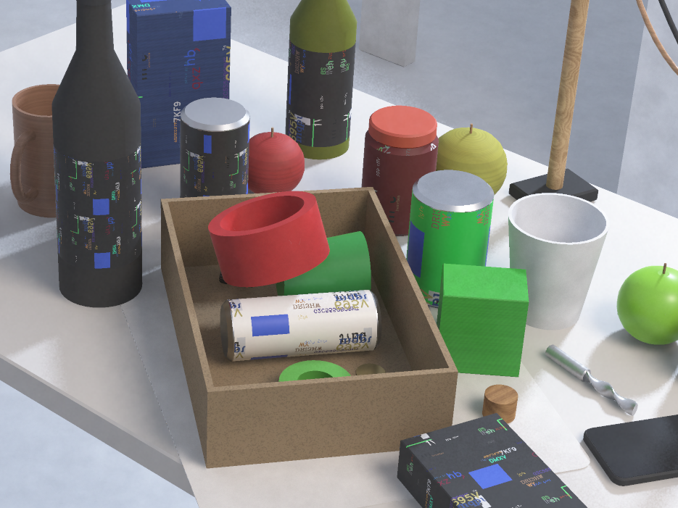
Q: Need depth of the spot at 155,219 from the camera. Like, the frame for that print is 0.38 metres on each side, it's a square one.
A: 1.64 metres
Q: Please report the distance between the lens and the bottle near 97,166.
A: 1.42 metres
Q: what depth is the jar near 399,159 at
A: 1.58 metres
